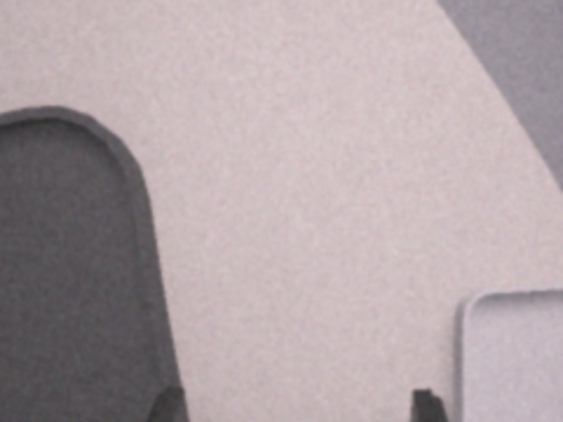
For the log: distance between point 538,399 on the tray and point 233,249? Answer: 14 centimeters
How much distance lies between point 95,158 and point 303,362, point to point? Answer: 12 centimeters
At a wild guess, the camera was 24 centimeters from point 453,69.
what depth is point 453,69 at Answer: 23 centimeters
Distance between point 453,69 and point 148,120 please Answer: 13 centimeters
